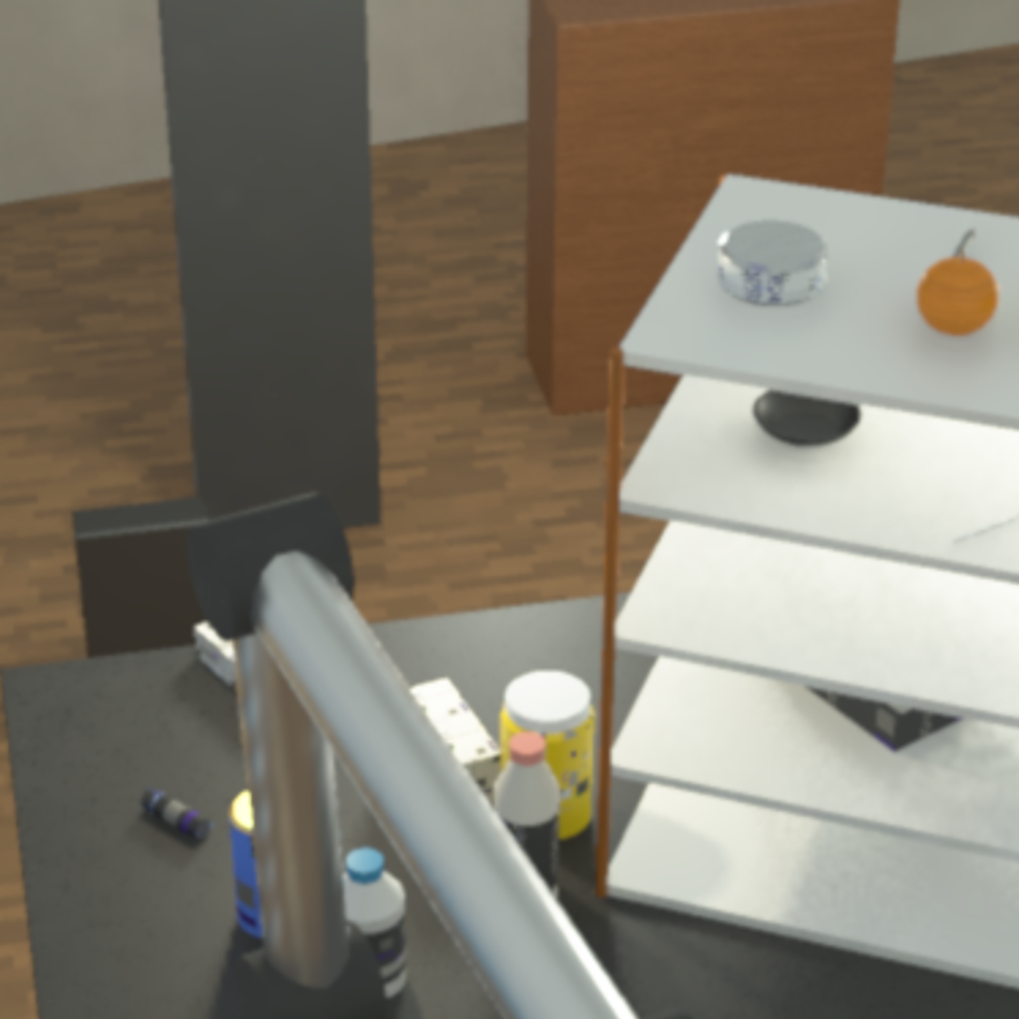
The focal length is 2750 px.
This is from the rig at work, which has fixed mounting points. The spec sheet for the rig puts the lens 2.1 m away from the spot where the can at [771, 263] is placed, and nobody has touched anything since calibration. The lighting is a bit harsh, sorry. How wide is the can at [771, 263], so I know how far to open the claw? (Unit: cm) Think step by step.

Depth = 210.0 cm (as stated)
Opposite edges: (719, 263), (826, 263)
Apparent size = 826 − 719 = 107 px
True size = depth × apparent size ÷ focal length = 210.0 × 107 ÷ 2750 = 8.2 cm
